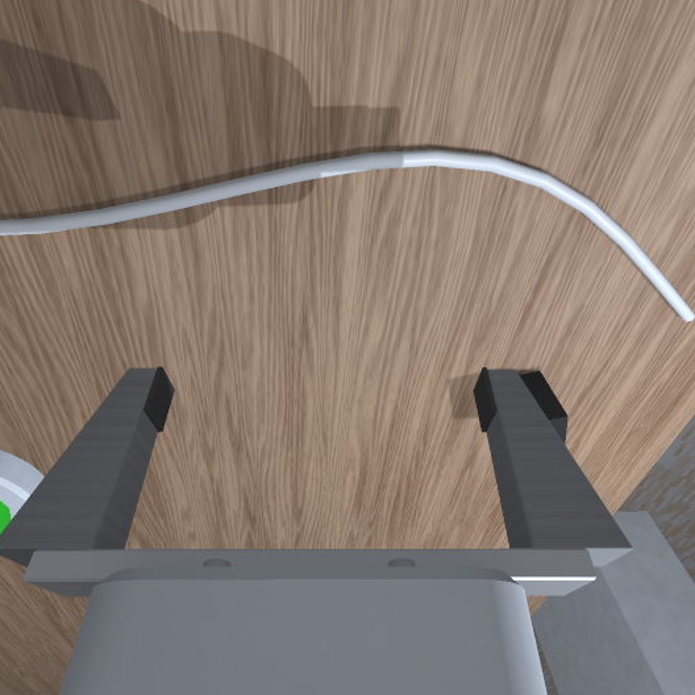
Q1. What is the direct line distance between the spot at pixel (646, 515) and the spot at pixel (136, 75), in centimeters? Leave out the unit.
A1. 220.5

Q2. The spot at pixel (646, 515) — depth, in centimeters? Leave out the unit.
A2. 178.7

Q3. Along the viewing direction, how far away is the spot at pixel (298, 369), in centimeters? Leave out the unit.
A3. 27.4

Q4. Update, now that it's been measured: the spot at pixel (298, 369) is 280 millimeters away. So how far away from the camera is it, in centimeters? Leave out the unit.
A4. 28

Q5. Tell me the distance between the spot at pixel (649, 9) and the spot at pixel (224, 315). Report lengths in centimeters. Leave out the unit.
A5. 23.4

